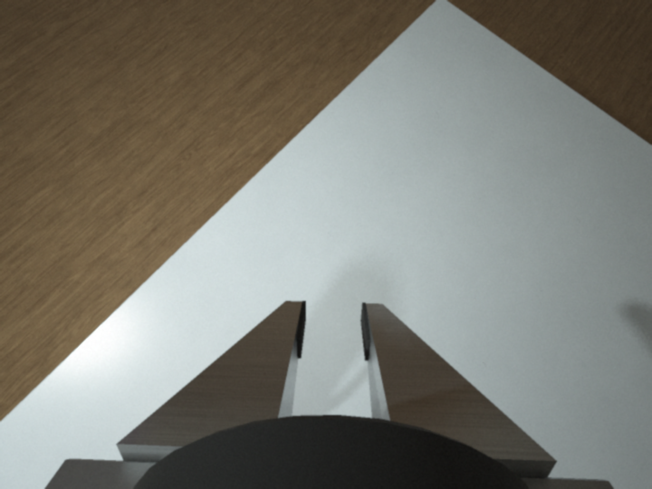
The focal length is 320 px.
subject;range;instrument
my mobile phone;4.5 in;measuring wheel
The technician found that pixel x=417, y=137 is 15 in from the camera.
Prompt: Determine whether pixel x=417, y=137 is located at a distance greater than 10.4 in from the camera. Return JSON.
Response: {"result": true}

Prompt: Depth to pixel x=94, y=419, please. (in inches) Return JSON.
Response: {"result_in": 11.1}

